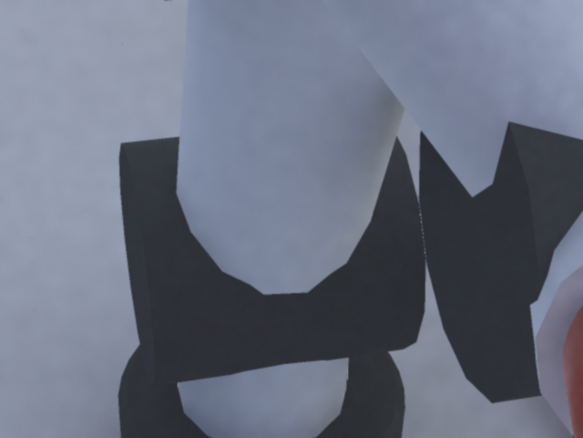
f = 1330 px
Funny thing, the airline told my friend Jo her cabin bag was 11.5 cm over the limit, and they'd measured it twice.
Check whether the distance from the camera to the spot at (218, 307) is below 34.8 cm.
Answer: no
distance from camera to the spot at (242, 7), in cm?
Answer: Roughly 35.8 cm from the viewpoint.
